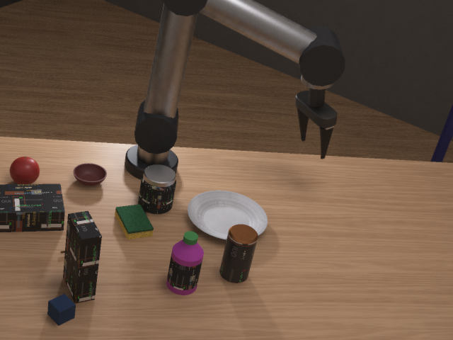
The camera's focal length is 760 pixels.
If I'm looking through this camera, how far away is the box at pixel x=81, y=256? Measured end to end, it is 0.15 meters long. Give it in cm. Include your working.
Physical span ≈ 15.0 cm, as given
Edge pixels: (78, 303), (86, 211)
Span in the image = sqrt((86 - 78)^2 + (303 - 211)^2) = 92 px
Depth = focal length * physical span / span in the image = 760 * 15.0 / 92 = 123.9 cm
